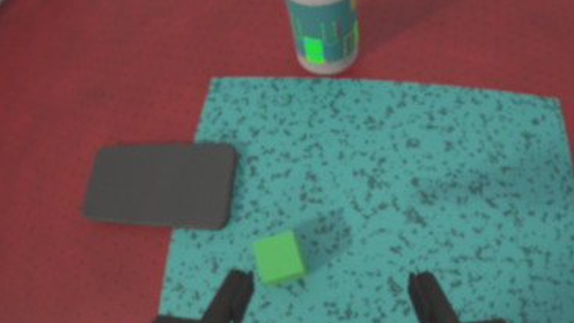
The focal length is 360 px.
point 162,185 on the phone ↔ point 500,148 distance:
0.27 meters
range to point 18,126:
0.36 meters
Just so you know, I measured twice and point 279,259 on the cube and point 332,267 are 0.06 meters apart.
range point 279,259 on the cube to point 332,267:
0.06 meters
